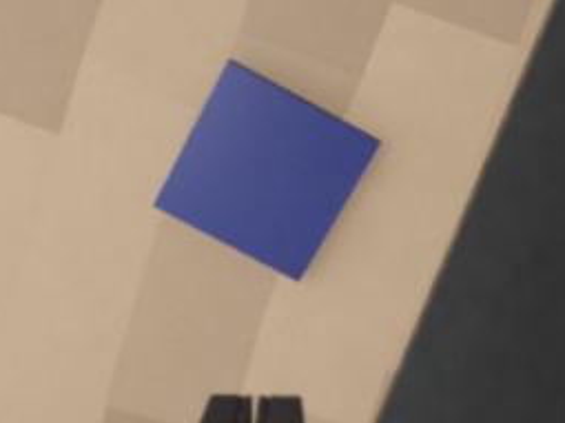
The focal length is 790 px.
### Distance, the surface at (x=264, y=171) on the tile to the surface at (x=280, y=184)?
Approx. 0.006 m.

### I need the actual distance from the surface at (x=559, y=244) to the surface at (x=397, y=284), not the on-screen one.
Approx. 0.332 m.

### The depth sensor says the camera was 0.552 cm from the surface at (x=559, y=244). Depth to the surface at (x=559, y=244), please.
Roughly 0.552 m. The 0.552 cm figure must have the wrong number or unit.

